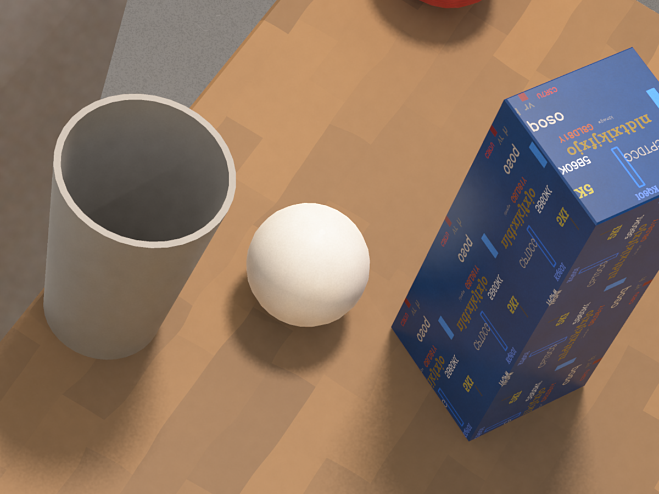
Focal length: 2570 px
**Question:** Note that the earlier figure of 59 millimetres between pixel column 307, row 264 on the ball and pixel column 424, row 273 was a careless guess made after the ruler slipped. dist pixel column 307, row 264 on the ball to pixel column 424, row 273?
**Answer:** ~53 millimetres

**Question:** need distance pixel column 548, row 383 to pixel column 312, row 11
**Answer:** ~243 millimetres

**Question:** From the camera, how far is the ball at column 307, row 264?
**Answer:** 1152 millimetres or so.

